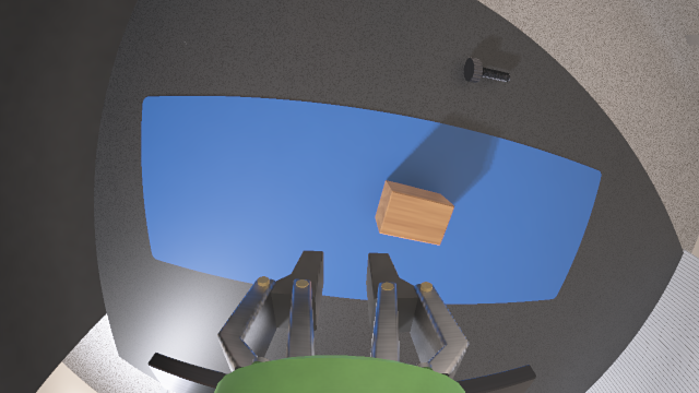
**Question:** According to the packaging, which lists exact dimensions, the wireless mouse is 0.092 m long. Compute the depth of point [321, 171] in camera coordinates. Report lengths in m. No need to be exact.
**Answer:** About 0.25 m

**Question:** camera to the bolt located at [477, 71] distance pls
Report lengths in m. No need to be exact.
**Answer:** About 0.2 m

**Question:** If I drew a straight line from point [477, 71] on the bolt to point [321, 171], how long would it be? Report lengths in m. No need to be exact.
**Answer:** About 0.17 m

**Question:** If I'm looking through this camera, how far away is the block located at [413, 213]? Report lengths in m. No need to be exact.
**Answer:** About 0.22 m

